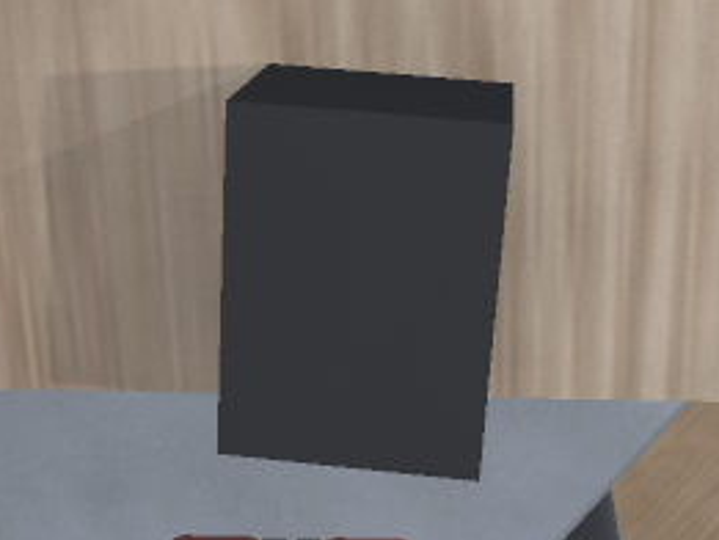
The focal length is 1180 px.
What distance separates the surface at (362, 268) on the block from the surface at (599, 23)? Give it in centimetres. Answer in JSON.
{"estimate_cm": 6.1}

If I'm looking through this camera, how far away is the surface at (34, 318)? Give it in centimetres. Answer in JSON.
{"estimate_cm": 23.2}

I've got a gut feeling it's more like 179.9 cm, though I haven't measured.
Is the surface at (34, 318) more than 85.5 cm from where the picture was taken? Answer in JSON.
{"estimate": false}

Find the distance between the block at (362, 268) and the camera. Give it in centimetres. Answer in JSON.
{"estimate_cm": 18.4}

